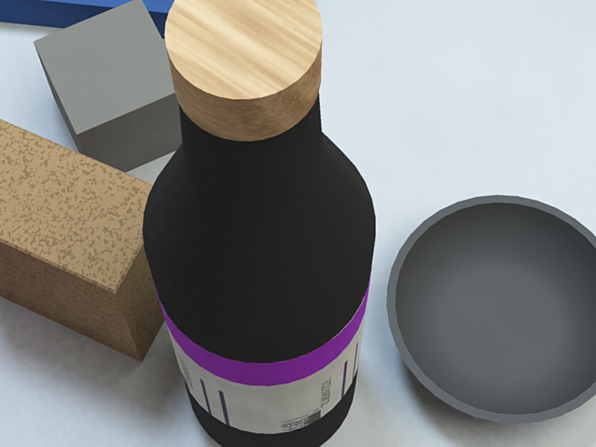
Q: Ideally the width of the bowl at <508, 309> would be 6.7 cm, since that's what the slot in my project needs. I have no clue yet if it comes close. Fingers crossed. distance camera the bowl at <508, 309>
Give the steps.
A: Real size ≈ 8.2 cm
Endpoints: (421, 223), (594, 395)
Size in the image = √((594 - 421)² + (395 - 223)²) = 244 px
Focal length ≈ 1250 px
Depth = focal length × real size / size in the image = 1250 × 8.2 / 244 = 42.0 cm
